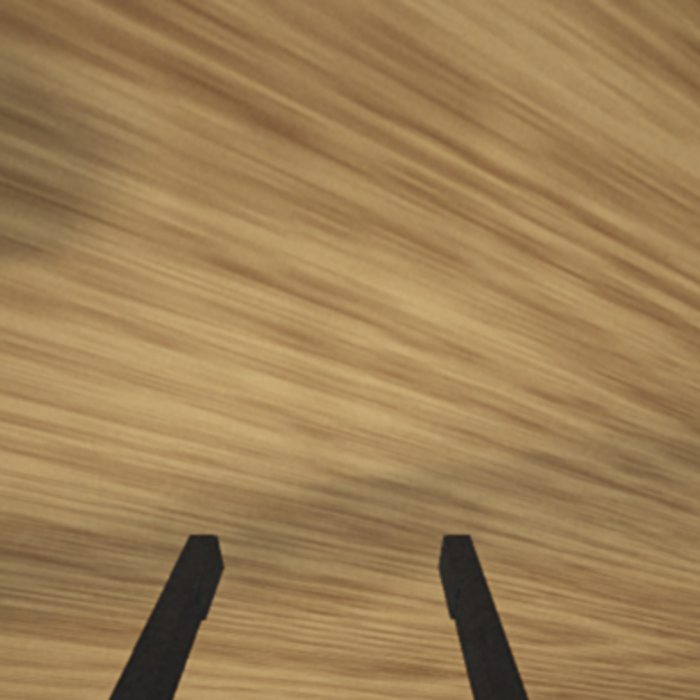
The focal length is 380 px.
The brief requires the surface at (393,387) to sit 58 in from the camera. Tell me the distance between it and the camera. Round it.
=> 5 in
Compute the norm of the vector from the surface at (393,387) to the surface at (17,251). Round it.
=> 4 in
